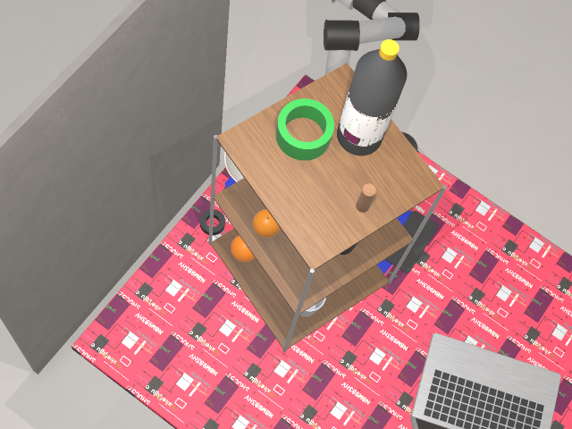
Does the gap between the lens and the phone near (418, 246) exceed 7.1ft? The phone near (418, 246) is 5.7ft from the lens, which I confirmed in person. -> no
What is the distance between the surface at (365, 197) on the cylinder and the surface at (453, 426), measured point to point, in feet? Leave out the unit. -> 1.8
